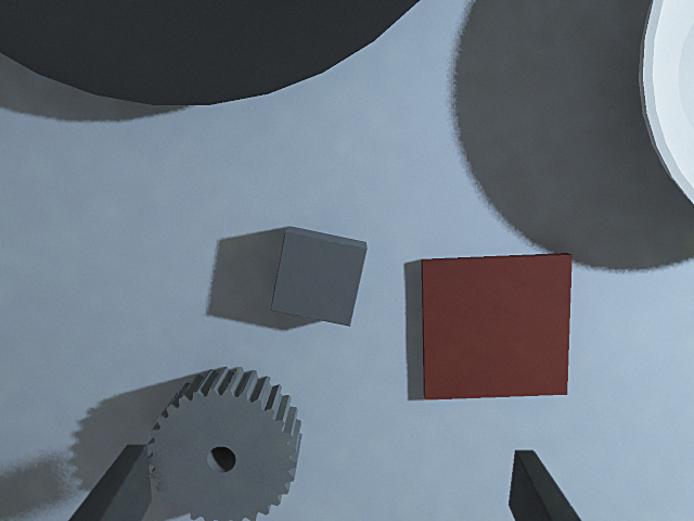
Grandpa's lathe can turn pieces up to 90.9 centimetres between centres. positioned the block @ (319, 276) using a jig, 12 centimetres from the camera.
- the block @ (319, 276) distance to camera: 12 centimetres
